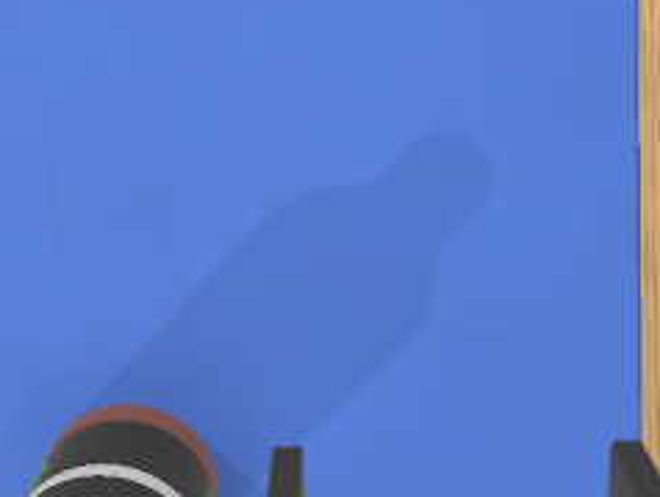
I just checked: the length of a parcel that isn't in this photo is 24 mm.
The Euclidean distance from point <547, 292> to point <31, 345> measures 186 mm.
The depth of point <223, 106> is 368 mm.
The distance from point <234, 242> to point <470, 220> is 83 mm.
